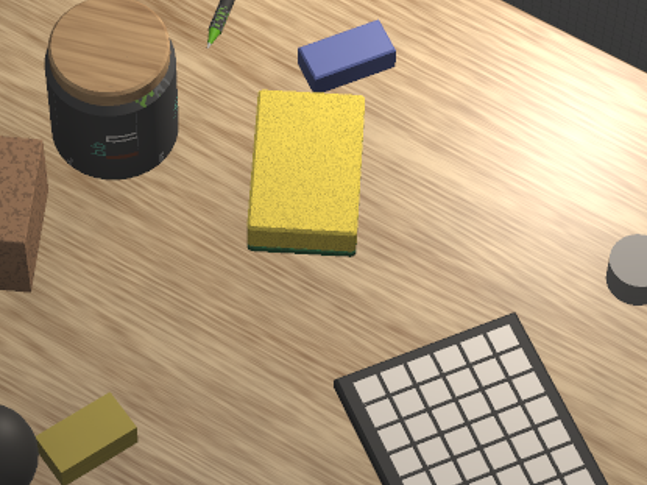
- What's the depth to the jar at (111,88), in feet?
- 6.5 ft.
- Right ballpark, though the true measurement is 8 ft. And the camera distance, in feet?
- 8 ft.
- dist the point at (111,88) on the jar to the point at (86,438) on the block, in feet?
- 0.9 ft.
